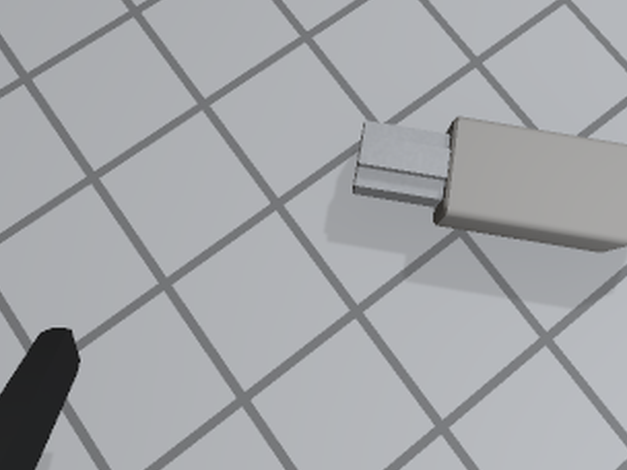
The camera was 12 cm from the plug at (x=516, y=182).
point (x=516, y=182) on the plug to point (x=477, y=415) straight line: 4 cm
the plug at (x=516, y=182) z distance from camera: 12 cm
